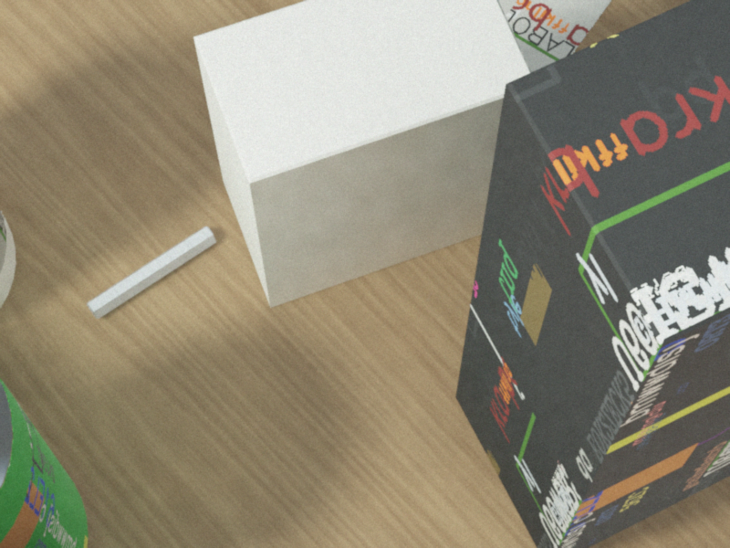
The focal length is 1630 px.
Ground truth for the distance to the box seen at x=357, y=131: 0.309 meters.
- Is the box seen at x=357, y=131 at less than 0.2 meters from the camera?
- No
